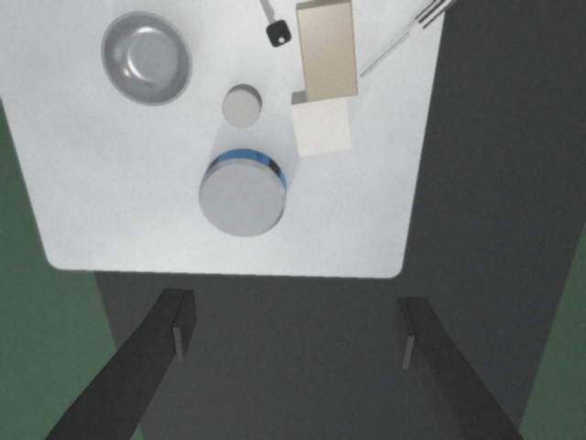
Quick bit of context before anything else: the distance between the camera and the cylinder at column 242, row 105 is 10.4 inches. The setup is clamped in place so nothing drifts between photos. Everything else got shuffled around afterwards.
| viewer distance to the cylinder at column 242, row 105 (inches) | 10.4 |
